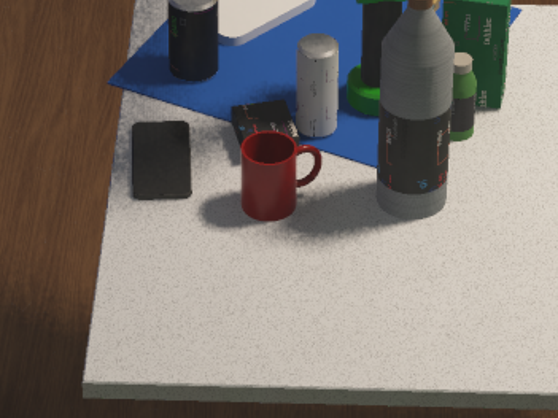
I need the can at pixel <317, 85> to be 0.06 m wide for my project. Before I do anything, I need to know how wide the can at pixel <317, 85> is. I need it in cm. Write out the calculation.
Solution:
Depth ≈ 323.5 cm
Opposite edges: (296, 85), (337, 85)
Size in the image = 337 - 296 = 41 px
Focal length ≈ 2550 px
True size = depth × size in the image / focal length = 323.5 × 41 / 2550 = 5.2 cm
